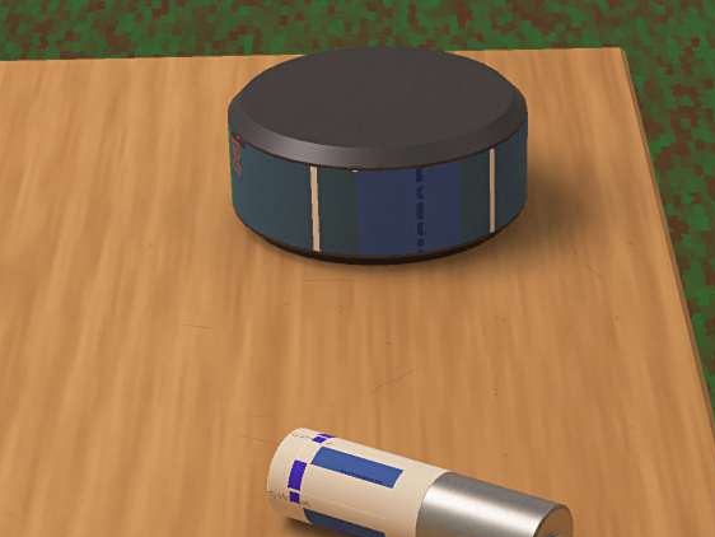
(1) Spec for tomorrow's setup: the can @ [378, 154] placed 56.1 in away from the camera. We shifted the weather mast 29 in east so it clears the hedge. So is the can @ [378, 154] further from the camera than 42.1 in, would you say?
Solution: no
